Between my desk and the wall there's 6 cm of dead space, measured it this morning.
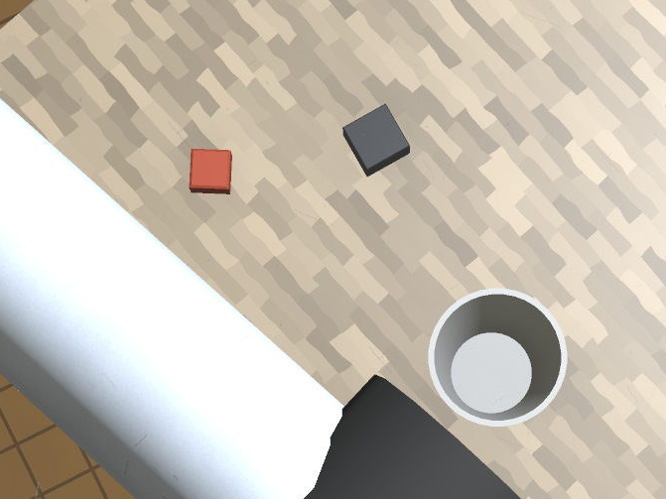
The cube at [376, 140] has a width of 3 cm.
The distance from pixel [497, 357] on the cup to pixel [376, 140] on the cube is 13 cm.
